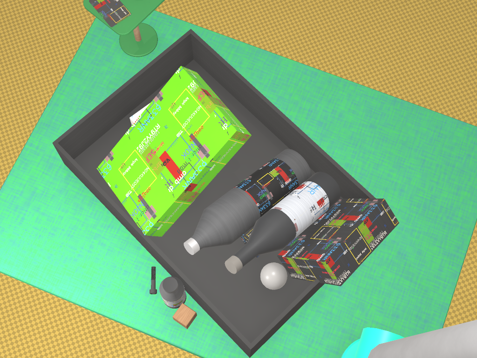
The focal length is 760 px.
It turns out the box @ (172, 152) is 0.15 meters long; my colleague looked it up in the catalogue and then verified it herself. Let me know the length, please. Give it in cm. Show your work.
Real size = 15.0 cm (from the question)
No estimate is needed, so the answer is 15.0 cm.
